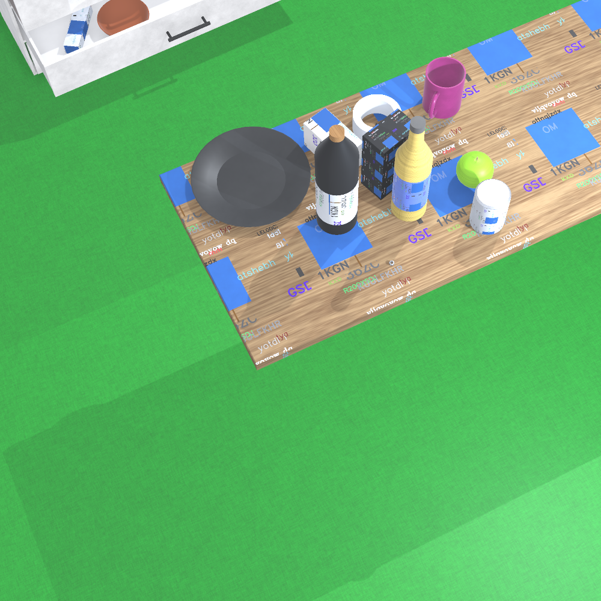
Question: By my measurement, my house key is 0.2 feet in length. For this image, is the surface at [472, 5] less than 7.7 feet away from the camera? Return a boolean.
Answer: false

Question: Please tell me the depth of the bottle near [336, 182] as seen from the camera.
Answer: 6.8 feet

